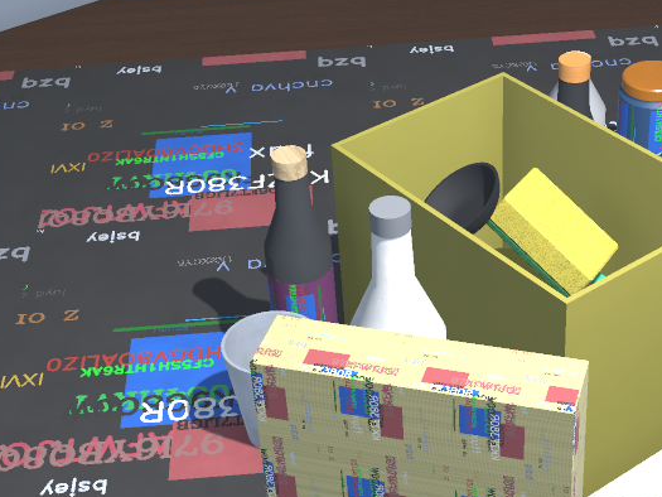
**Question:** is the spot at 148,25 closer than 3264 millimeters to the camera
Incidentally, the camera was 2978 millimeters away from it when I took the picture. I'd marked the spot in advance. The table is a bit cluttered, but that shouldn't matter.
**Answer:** Yes.

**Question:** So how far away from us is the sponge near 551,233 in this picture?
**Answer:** About 1078 millimeters.

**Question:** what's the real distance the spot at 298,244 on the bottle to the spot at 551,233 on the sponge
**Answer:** About 195 millimeters.

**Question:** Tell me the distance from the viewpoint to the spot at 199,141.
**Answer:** About 1510 millimeters.

